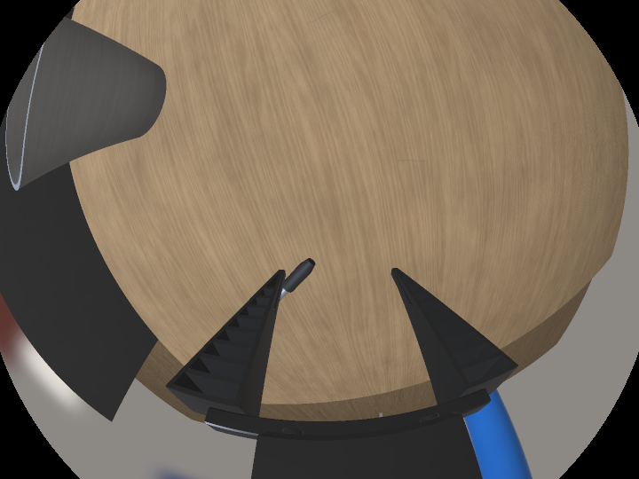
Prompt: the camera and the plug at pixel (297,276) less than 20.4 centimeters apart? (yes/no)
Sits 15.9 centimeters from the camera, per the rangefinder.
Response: yes

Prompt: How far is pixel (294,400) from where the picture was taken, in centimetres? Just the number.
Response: 28.4

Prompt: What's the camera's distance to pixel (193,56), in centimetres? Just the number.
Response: 9.6

